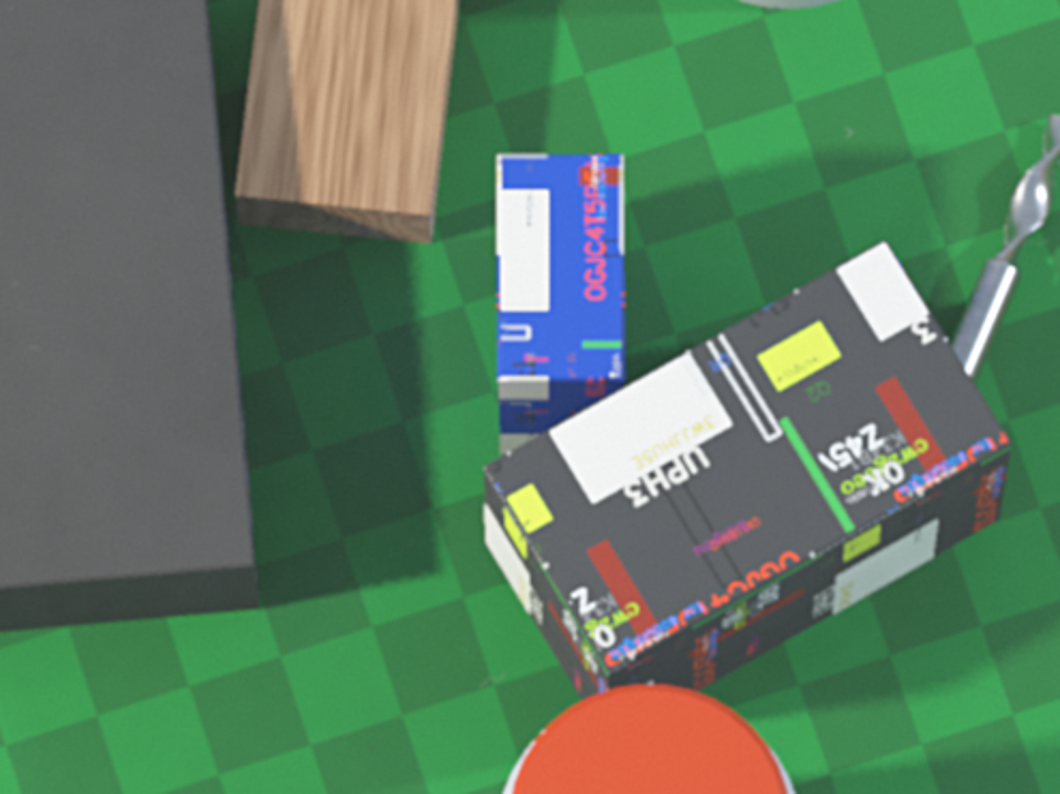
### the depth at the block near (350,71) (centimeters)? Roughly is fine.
267 cm

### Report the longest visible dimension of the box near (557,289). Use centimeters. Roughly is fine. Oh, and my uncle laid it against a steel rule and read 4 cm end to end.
4 cm

